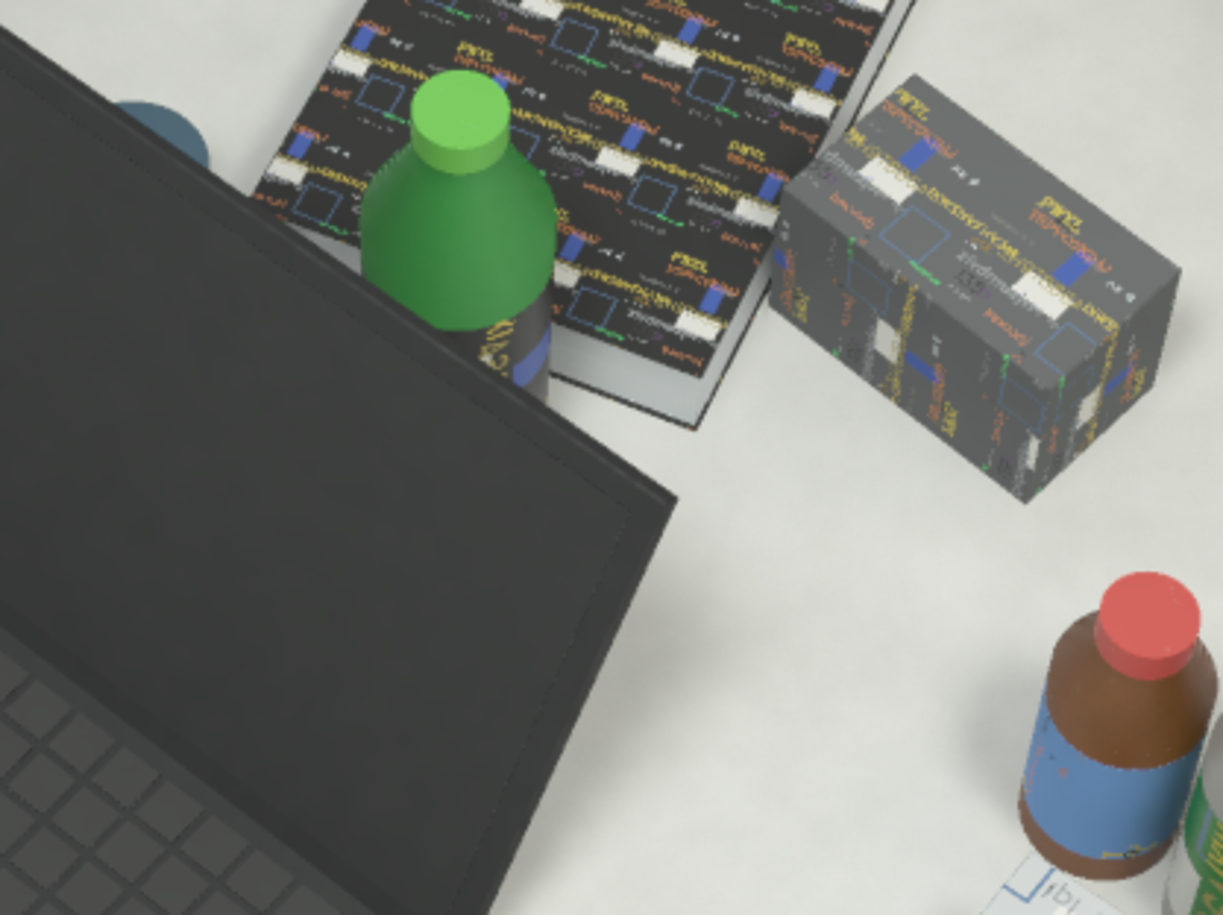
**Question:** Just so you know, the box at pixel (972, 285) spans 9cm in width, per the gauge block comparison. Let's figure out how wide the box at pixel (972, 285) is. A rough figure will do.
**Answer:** 9cm

